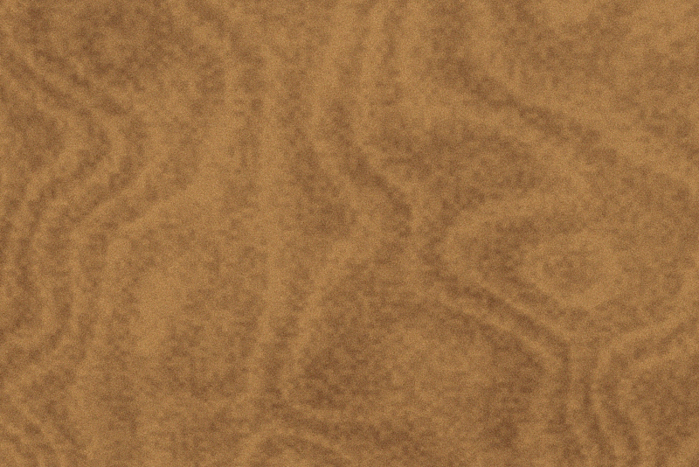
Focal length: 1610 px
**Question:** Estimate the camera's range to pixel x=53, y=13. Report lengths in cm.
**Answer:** 50.1 centimetres

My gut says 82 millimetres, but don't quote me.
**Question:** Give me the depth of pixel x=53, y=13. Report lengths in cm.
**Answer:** 50.1 centimetres

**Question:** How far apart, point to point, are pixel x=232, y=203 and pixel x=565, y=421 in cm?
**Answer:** 13.8 centimetres

